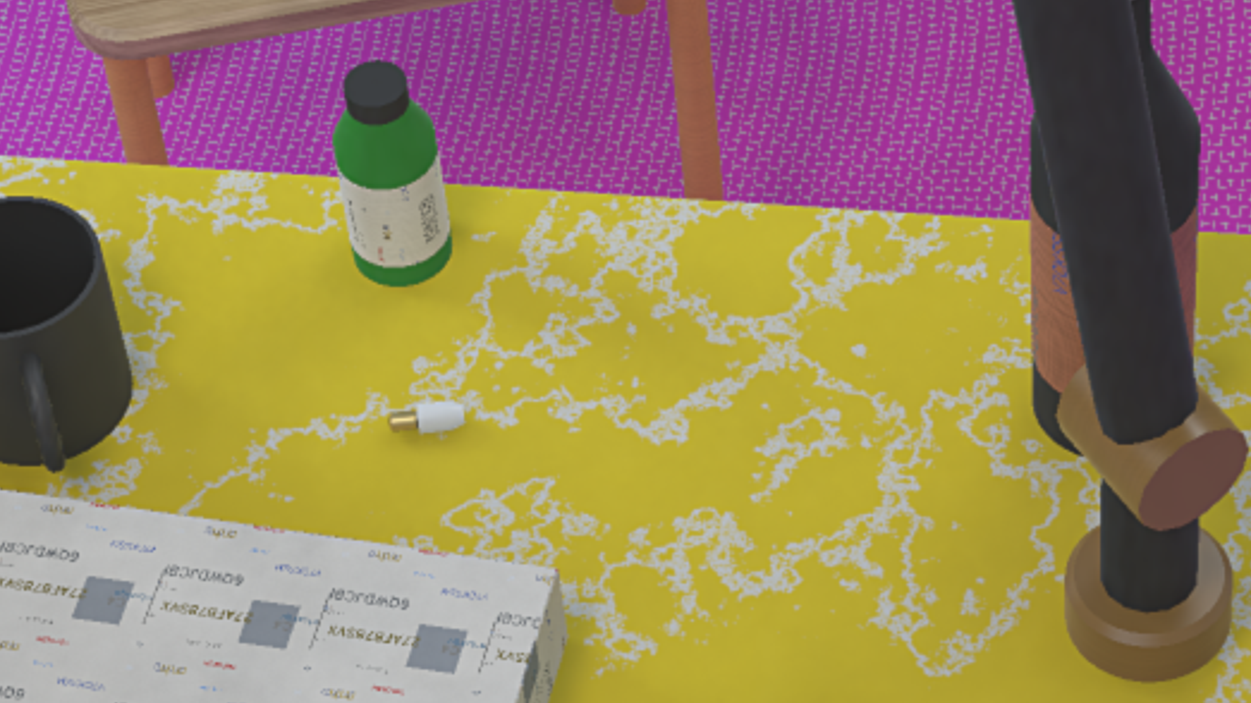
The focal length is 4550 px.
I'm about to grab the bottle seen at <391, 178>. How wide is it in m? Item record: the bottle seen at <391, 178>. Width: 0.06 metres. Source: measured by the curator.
0.06 metres wide.

